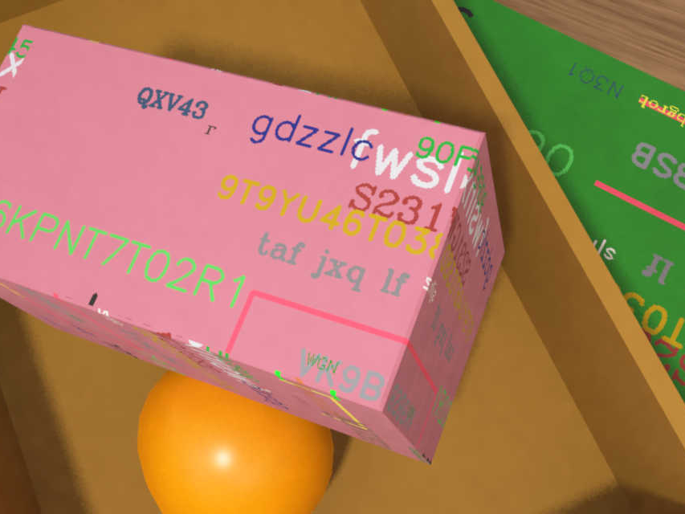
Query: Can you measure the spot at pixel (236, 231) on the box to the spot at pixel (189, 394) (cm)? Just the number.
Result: 8.4
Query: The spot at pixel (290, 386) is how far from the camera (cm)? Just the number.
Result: 19.9
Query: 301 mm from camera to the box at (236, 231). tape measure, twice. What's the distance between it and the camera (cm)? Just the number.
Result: 30.1
